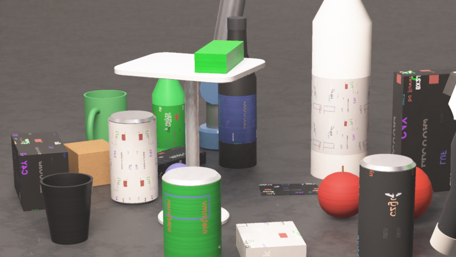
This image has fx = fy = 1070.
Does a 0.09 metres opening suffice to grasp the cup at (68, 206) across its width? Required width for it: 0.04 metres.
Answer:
Yes
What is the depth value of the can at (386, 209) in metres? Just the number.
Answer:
1.24
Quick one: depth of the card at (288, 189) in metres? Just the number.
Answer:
1.56
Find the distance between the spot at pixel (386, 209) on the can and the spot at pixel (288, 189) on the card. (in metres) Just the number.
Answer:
0.34
